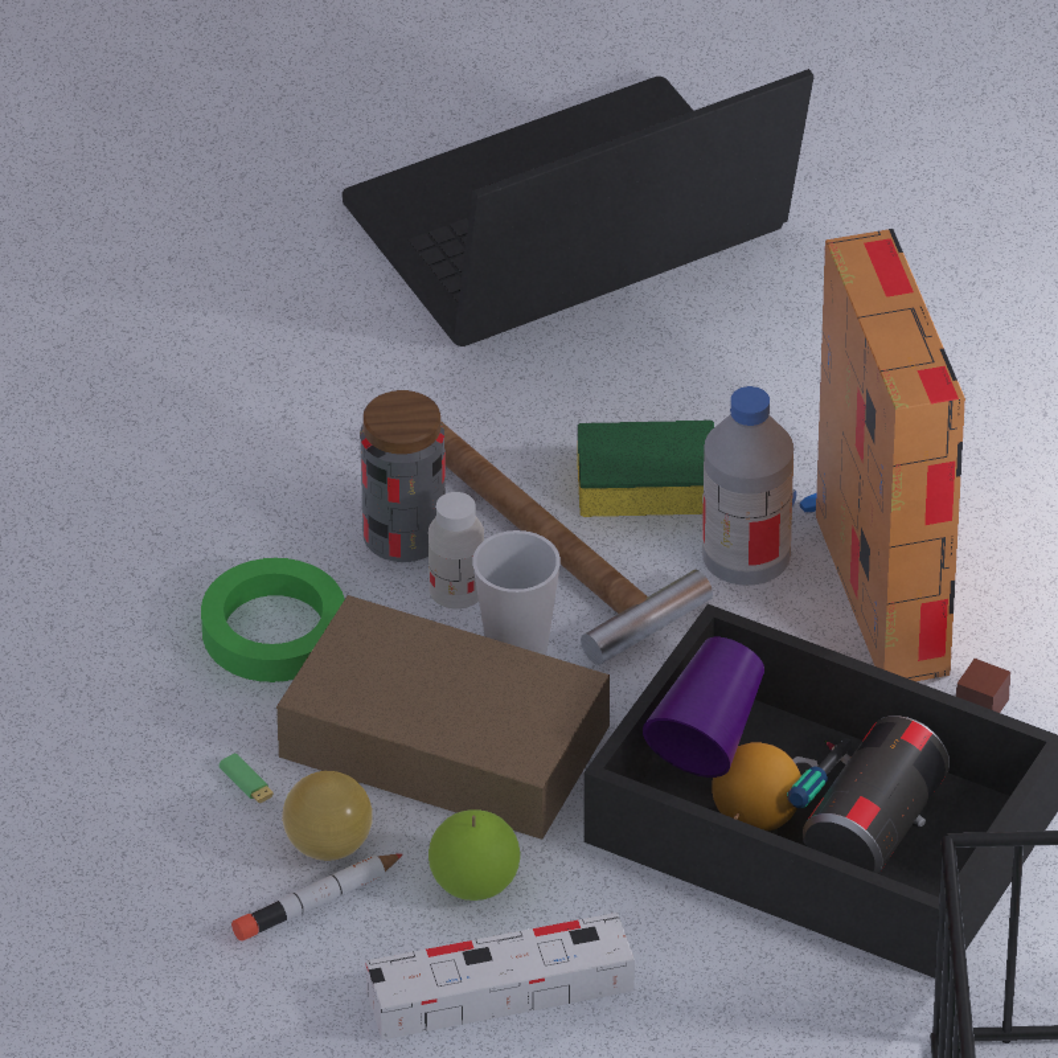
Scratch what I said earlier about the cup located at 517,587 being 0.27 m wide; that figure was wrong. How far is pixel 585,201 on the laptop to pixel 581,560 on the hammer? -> 0.31 m
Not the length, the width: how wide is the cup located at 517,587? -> 0.06 m
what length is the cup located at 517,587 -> 0.09 m
